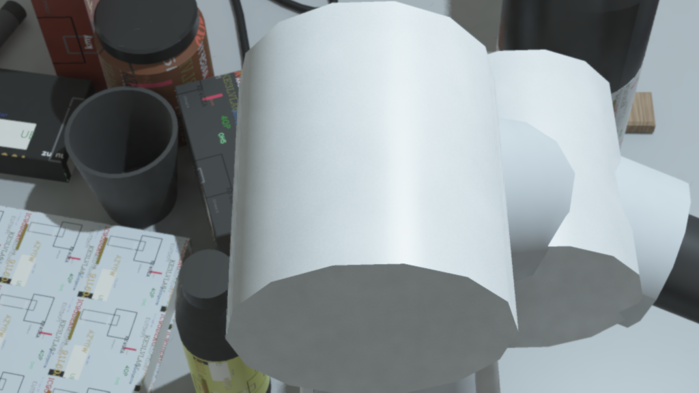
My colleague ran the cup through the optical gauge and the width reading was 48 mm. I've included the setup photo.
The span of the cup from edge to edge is 48 mm.
